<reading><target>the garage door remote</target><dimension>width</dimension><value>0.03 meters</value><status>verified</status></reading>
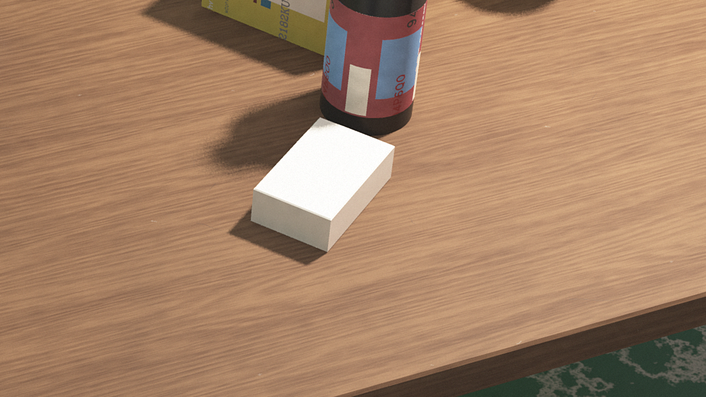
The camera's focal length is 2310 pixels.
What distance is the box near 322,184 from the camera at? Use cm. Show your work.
Physical span ~ 6.0 cm
Endpoints: (286, 153), (358, 214)
Span in the image = sqrt((358 - 286)**2 + (214 - 153)**2) = 94 px
Distance = focal length * physical span / span in the image = 2310 * 6.0 / 94 = 147.4 cm
